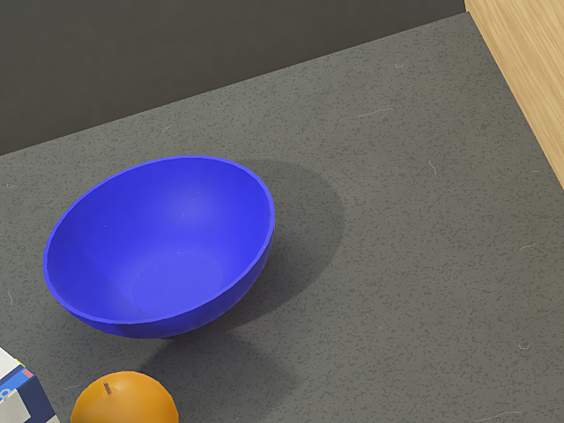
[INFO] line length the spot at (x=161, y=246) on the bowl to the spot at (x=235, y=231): 5.9cm
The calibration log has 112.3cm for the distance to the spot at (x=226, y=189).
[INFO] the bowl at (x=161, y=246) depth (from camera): 113.6cm
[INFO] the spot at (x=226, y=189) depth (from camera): 112.3cm
